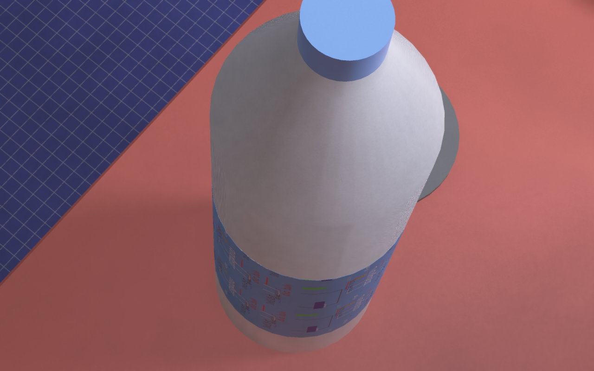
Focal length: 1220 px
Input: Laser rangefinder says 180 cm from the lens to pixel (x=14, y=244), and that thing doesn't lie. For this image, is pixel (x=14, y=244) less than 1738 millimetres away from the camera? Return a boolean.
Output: False
